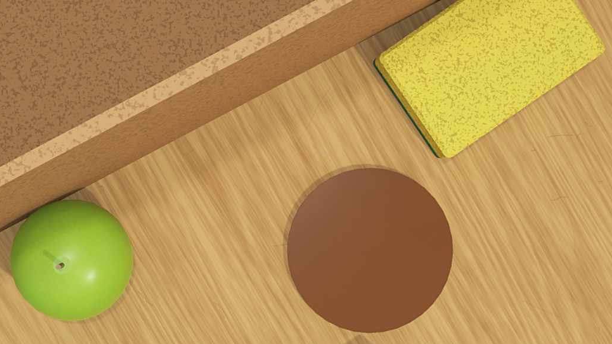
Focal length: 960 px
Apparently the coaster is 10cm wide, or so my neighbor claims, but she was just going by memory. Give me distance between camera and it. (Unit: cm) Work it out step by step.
Actual span ≈ 9.0 cm
Endpoints: (290, 270), (450, 230)
Span in pixels = √((450 − 290)² + (270 − 230)²) = 165 px
Distance from the camera = focal length × actual span ÷ span in pixels = 960 × 9.0 ÷ 165 = 52.4 cm
